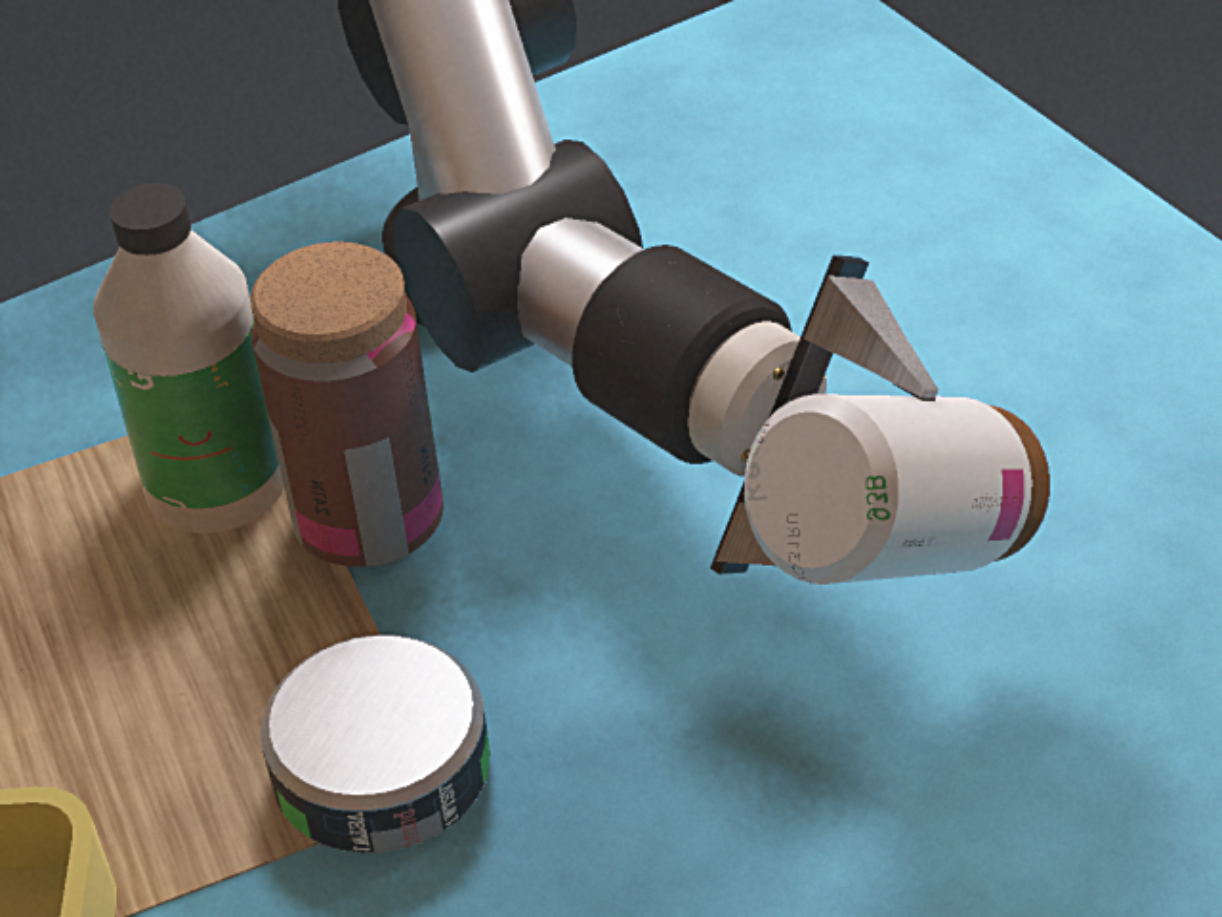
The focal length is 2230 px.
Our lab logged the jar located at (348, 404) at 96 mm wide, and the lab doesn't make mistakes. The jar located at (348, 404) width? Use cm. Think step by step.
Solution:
Physical size = 9.6 cm (from the question)
No estimate is needed, so the answer is 9.6 cm.
